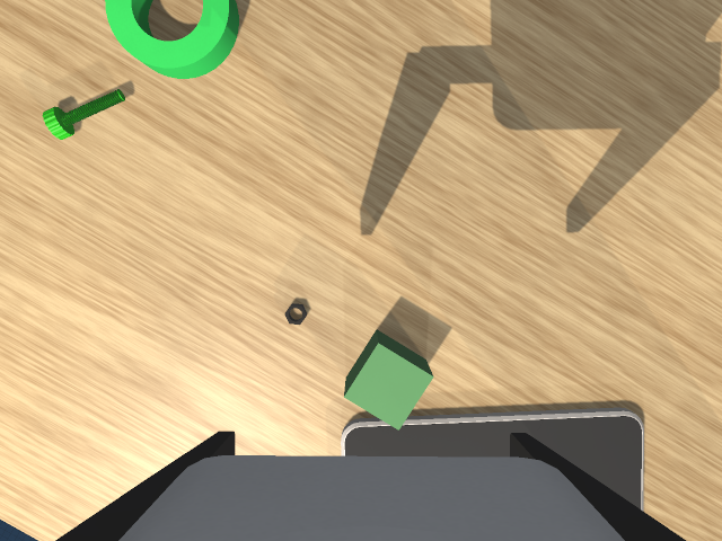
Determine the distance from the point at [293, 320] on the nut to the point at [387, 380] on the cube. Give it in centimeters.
6

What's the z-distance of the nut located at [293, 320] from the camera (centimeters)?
27

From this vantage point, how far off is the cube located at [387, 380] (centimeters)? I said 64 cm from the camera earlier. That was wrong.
24

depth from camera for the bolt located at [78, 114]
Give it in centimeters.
25

